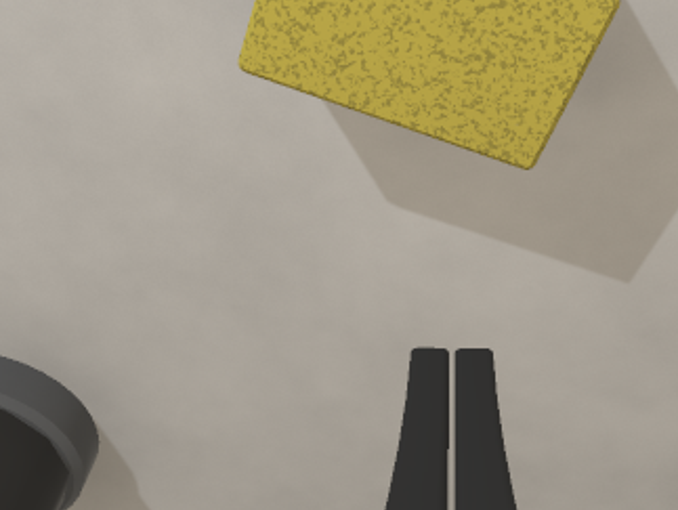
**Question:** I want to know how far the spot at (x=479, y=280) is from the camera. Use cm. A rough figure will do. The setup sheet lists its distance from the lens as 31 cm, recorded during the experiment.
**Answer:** 31 cm.

